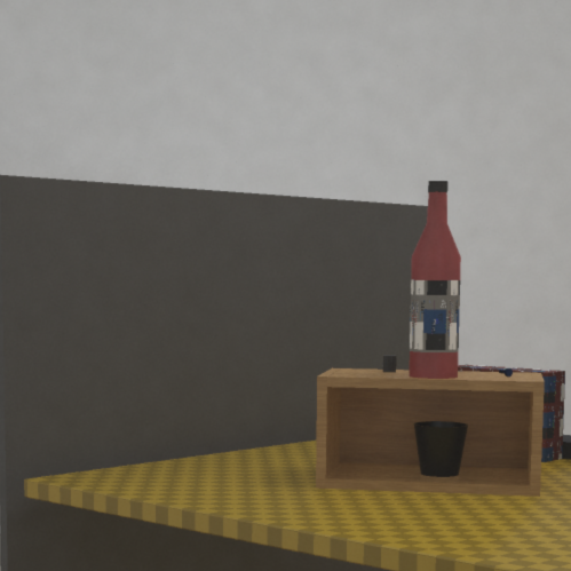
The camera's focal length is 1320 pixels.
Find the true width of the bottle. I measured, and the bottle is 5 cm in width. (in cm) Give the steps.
True span ≈ 5.0 cm (from the question)
Answer: 5.0 cm
